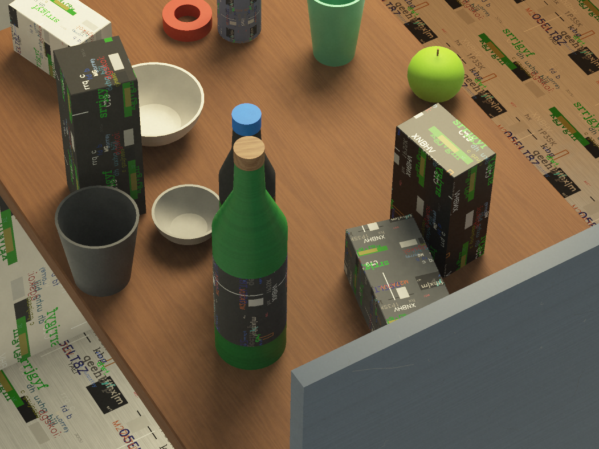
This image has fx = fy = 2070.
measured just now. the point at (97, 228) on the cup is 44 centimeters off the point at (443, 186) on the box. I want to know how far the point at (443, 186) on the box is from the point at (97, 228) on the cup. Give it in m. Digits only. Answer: 0.44
